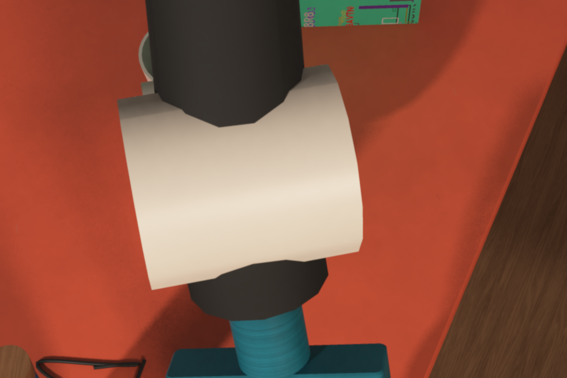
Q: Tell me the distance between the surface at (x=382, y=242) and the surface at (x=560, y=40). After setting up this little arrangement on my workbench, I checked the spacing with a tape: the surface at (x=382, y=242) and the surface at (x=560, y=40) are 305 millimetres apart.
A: 305 millimetres
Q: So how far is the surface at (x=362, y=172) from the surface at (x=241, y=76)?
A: 522 millimetres
